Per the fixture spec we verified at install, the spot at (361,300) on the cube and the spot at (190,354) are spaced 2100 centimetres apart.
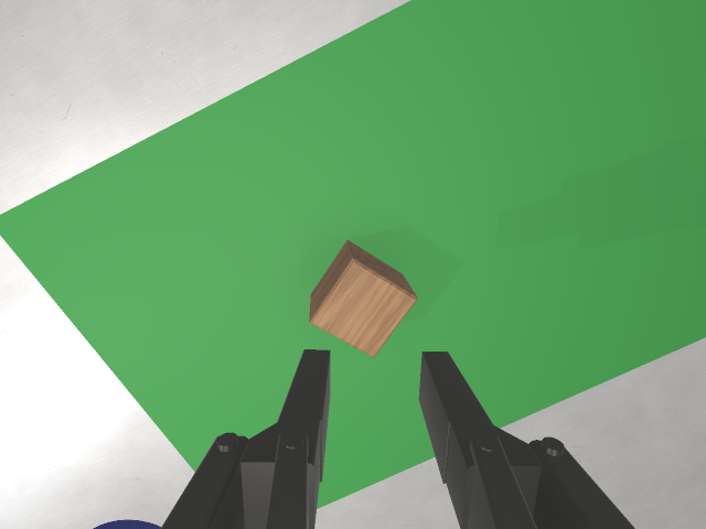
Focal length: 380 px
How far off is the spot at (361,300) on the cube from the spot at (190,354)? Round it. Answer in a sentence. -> About 14 centimetres, going by the photo. Is 2100 centimetres a typo?
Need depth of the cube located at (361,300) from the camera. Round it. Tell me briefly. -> Depth: 22 centimetres.
